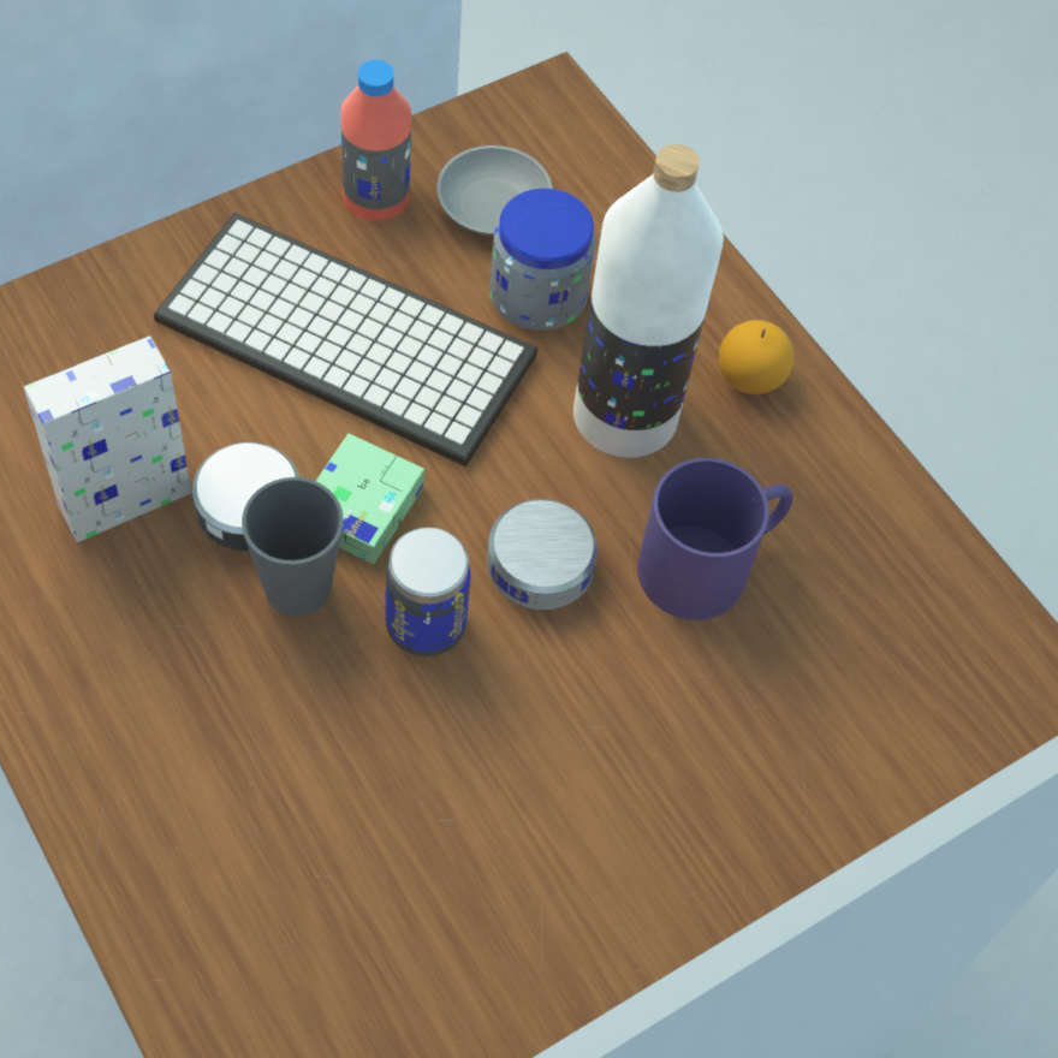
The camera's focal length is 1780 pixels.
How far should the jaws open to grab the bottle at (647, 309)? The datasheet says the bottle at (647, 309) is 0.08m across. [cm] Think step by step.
Actual span ≈ 8.0 cm (as stated)
No estimate is needed, so the answer is 8.0 cm.
